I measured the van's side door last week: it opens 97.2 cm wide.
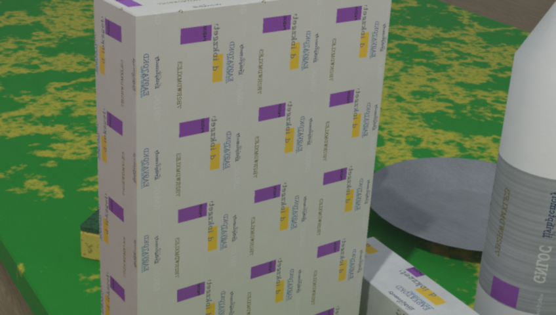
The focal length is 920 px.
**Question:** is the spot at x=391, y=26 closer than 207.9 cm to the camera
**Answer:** yes

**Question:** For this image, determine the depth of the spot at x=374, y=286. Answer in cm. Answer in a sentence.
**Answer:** I'd estimate 74.8 cm.

